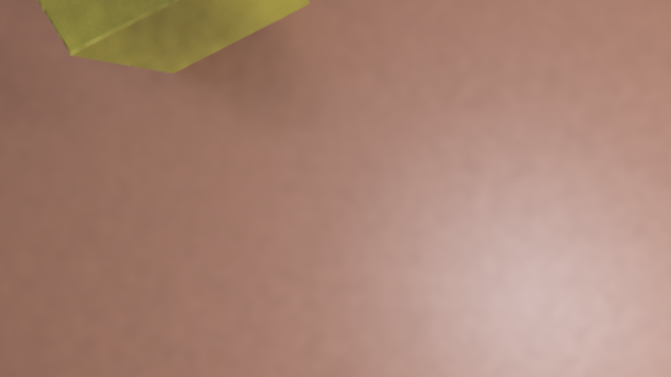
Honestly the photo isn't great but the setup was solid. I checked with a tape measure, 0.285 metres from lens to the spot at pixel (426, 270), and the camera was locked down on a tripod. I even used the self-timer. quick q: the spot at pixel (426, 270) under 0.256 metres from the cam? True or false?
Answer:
False
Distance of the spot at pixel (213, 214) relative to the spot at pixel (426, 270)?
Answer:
It comes to 0.113 metres.
